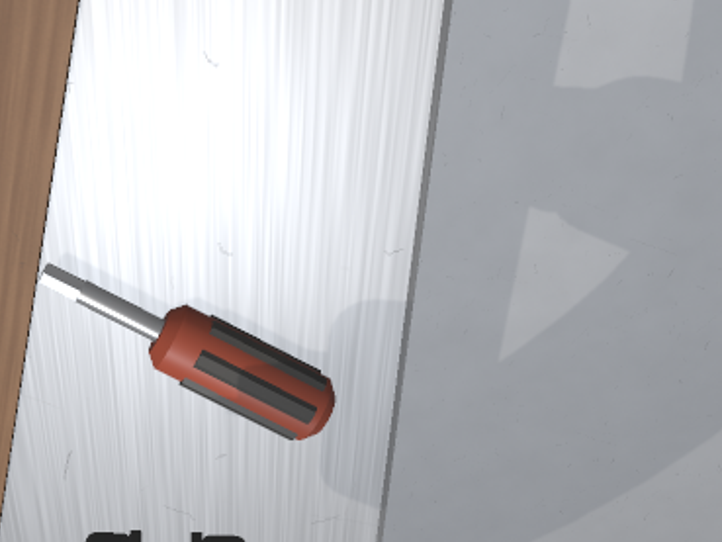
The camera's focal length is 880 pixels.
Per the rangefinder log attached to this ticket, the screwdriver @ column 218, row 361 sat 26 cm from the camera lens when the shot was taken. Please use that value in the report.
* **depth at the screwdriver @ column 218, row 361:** 26 cm
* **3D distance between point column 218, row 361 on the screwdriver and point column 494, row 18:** 90 cm
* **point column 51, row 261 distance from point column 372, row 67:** 11 cm
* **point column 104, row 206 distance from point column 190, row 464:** 10 cm
